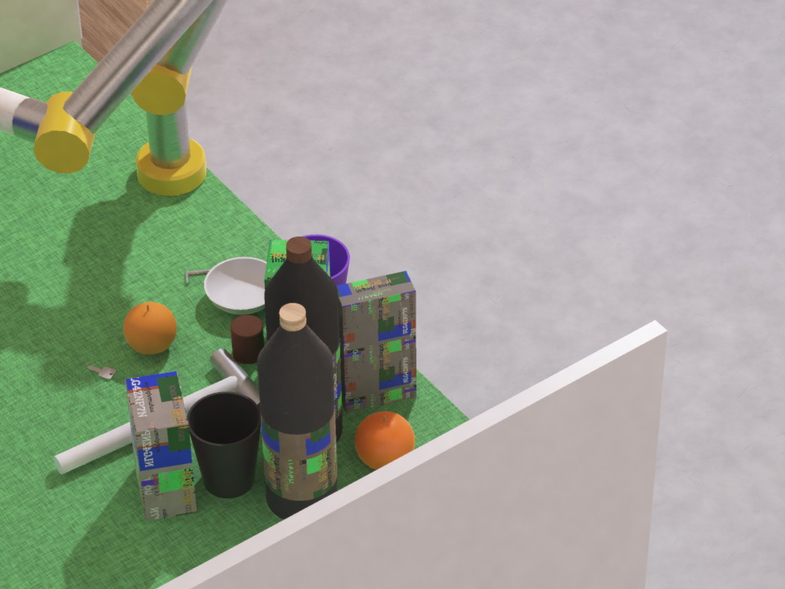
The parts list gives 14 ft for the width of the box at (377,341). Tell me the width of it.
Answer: About 0.3 ft, going by the photo. Is 14 ft a typo?
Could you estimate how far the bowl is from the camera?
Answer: 11.2 ft
